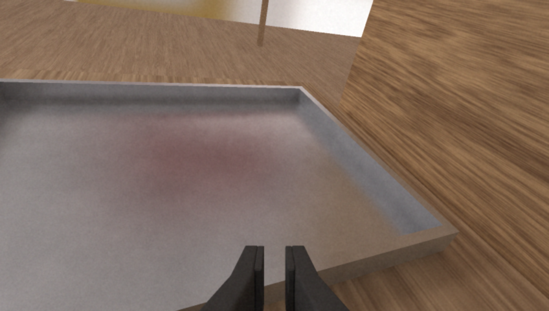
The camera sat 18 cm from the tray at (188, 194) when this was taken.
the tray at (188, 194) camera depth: 18 cm
